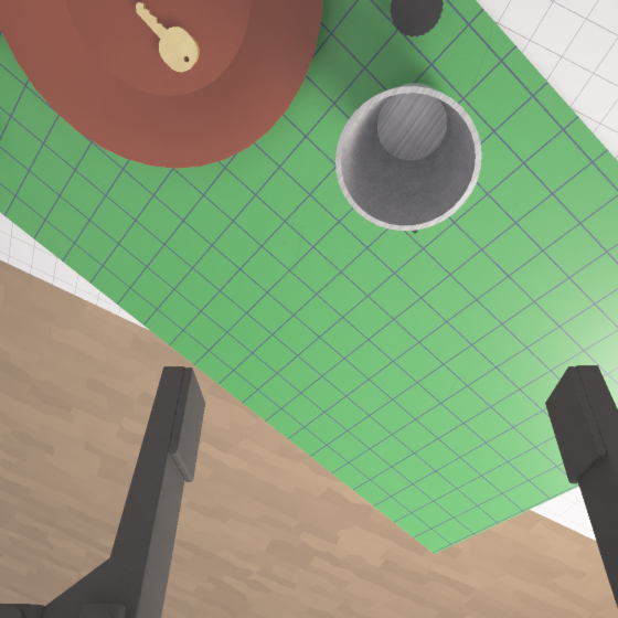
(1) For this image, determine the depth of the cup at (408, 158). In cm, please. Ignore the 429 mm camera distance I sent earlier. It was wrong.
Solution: About 37.2cm.
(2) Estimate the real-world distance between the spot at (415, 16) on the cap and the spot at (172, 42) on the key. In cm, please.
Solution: I get 16.4cm.
